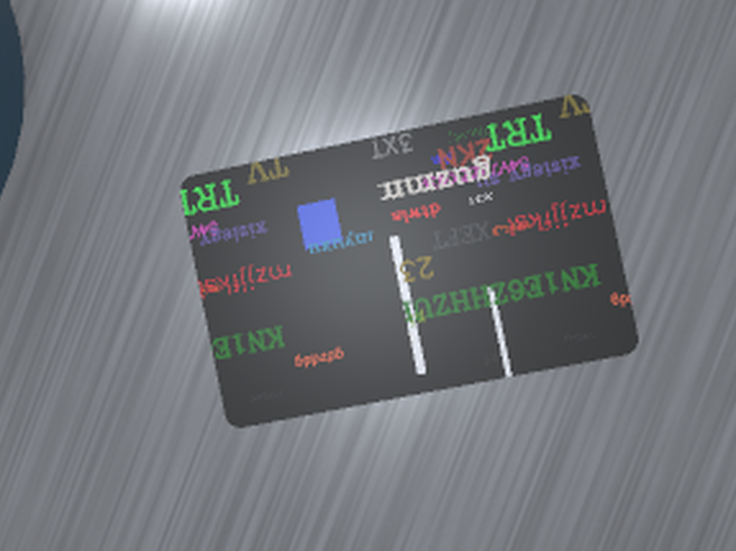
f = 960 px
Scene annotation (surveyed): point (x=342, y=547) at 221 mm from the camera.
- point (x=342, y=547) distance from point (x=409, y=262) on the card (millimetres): 67
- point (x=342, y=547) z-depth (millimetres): 221
